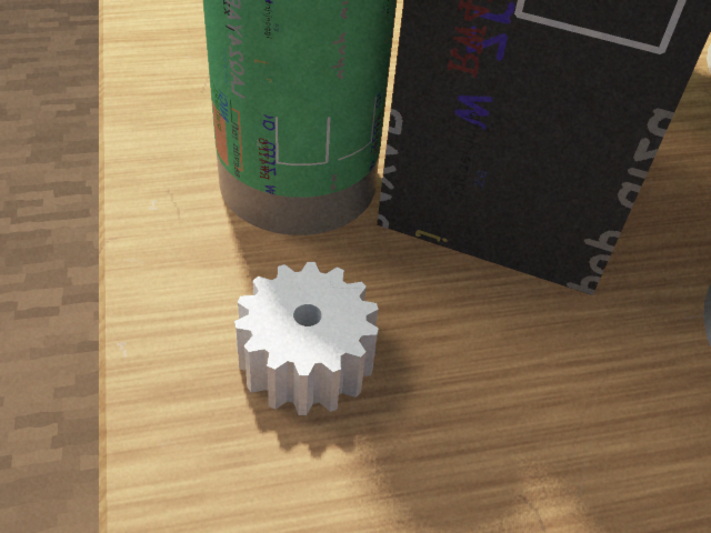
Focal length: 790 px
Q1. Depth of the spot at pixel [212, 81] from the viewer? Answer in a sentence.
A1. The depth is 20.5 cm.

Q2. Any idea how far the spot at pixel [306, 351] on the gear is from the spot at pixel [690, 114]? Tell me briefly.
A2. Estimated: 17.9 cm.

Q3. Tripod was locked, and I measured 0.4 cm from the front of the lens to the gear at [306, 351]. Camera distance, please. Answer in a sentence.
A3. Roughly 17.9 cm. The 0.4 cm figure must have the wrong number or unit.

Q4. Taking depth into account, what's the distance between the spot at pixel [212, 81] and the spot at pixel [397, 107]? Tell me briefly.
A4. 4.9 cm or so.

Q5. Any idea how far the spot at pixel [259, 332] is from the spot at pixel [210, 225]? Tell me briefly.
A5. About 5.6 cm, straight-line.

